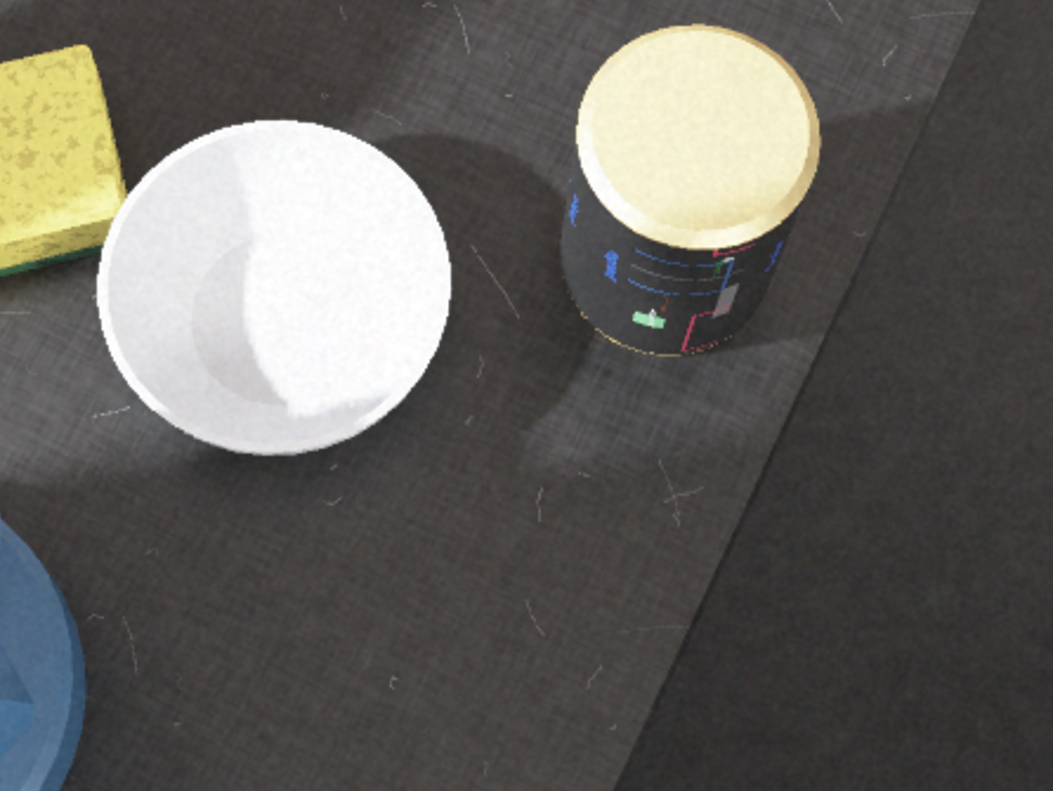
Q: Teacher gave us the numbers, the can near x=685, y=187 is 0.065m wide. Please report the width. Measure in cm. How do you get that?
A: Physical span ≈ 6.5 cm (your figure)
Answer: 6.5 cm
